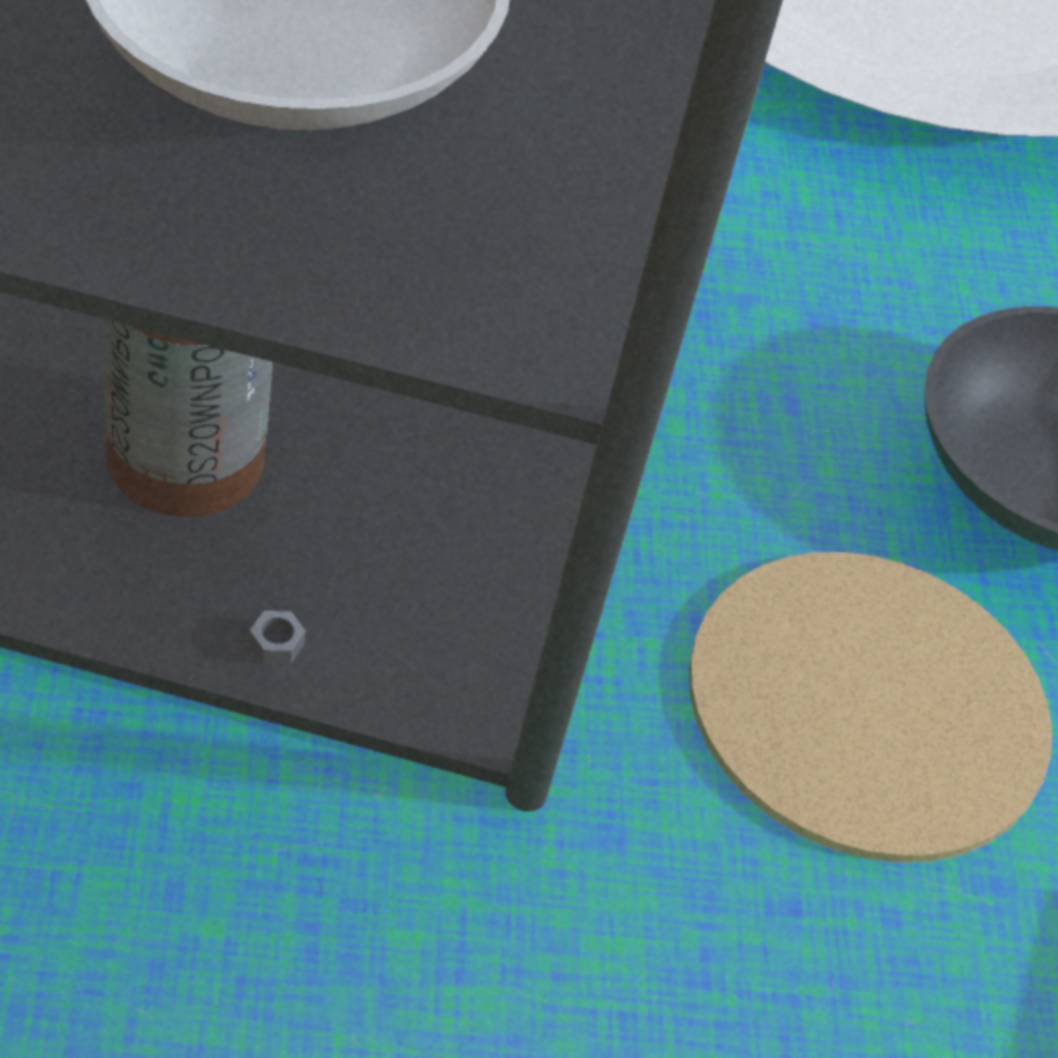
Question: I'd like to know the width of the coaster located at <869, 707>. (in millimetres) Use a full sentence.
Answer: The width of the coaster located at <869, 707> is 98 millimetres.

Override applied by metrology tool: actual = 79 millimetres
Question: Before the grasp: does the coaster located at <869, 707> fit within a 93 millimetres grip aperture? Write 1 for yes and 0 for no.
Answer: 1

